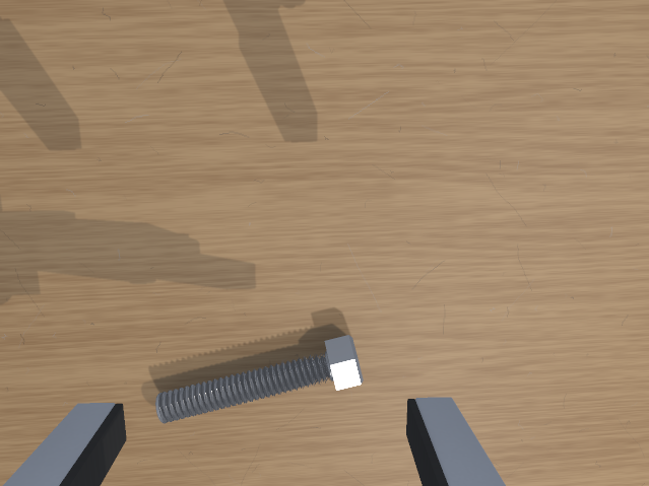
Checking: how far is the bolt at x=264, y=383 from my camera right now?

The depth is 7.5 inches.

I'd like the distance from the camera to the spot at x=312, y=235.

About 7.5 inches.

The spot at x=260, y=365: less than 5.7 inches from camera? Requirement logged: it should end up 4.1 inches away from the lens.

No.

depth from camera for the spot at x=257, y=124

About 7.1 inches.

